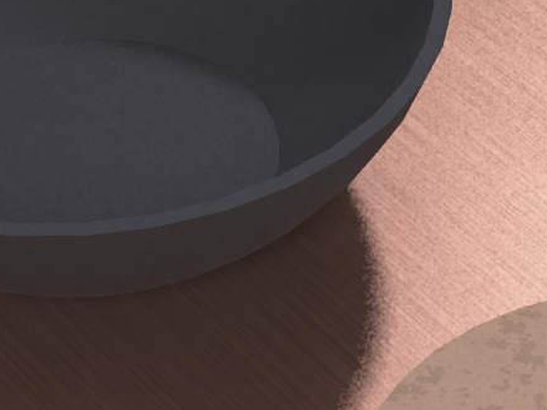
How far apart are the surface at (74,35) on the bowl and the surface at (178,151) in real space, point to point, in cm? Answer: around 3.8 cm
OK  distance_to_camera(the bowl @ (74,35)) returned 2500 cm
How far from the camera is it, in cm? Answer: I think there's been a mix-up: it looks like 55.1 cm, not 2500 cm.
